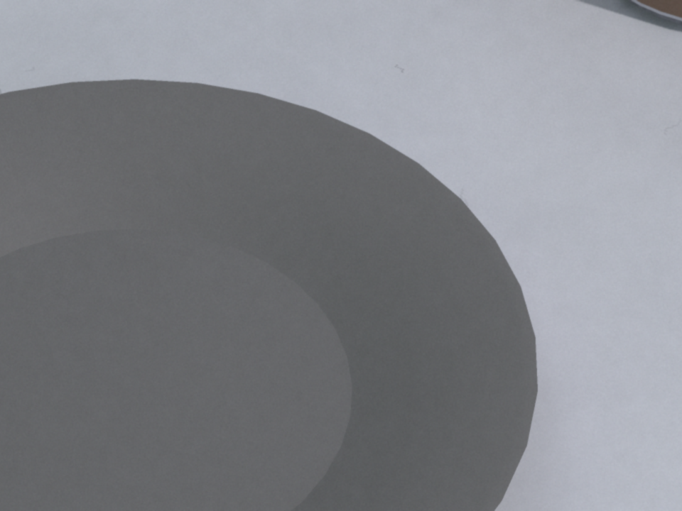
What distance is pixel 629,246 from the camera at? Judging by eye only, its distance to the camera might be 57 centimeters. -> 45 centimeters
